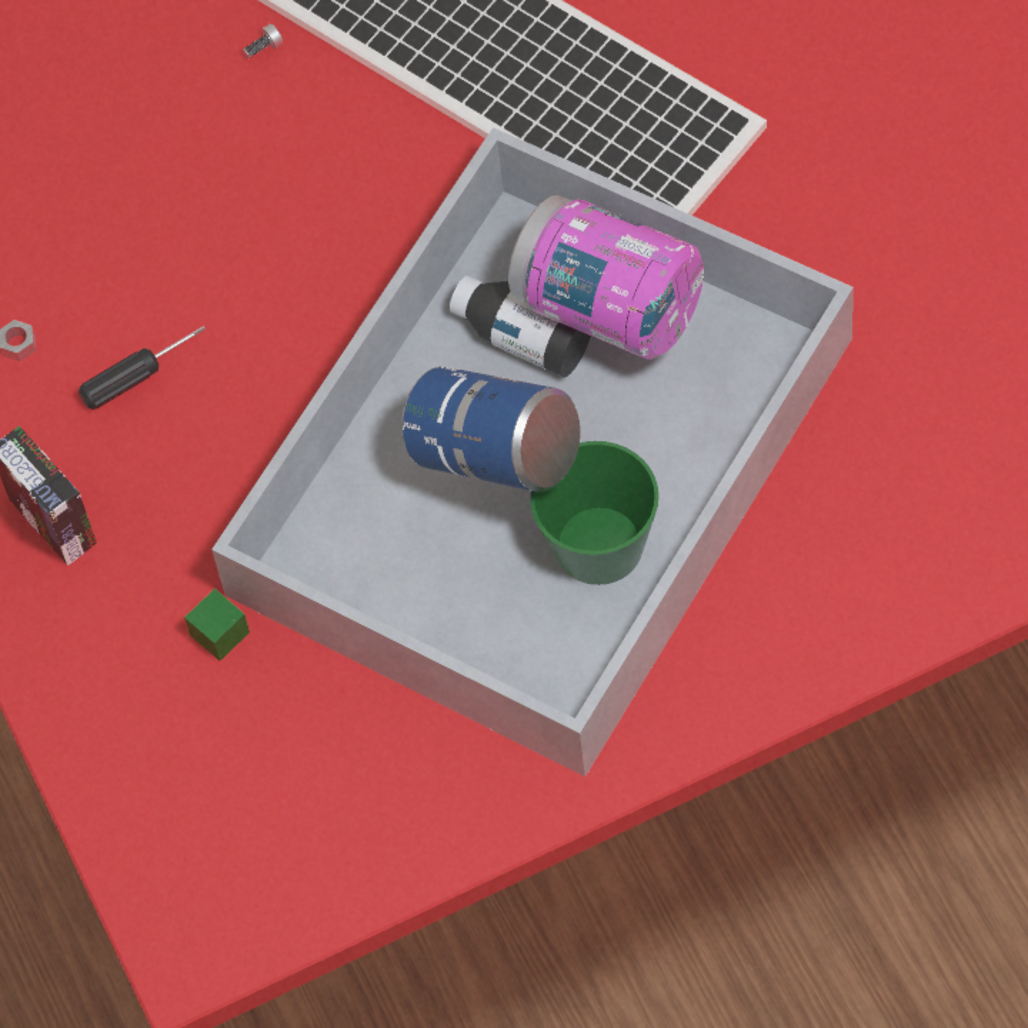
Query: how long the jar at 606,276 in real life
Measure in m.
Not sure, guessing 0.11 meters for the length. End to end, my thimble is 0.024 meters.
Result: 0.14 meters.
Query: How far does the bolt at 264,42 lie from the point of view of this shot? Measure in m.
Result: 3.05 meters.
